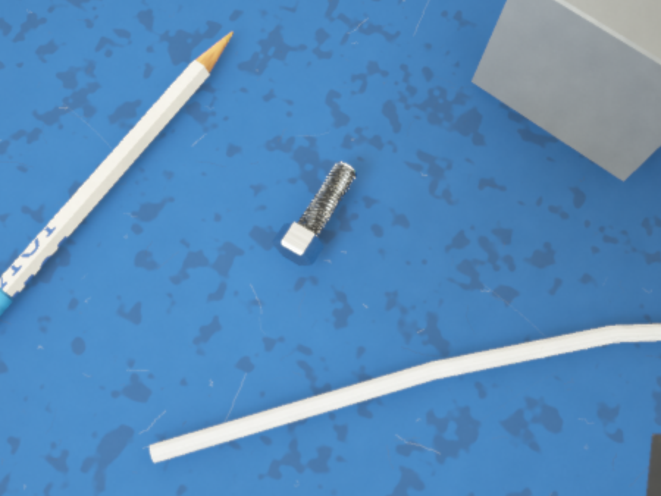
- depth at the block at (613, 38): 20 cm
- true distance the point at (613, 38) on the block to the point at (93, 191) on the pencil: 16 cm
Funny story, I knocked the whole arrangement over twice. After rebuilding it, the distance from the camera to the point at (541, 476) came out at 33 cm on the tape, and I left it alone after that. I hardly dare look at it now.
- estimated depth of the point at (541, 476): 33 cm
